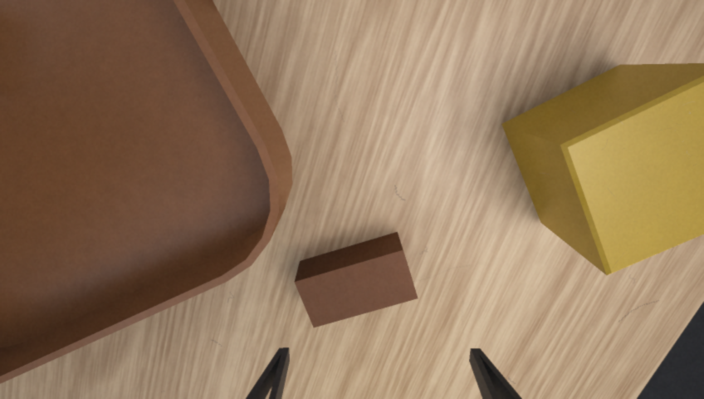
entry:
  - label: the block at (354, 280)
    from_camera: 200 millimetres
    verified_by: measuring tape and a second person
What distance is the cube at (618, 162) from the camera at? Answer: 143 millimetres
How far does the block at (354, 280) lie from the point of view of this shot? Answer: 200 millimetres
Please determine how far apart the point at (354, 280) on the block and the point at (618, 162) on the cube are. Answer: 125 millimetres
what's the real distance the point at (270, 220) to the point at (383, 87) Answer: 85 millimetres
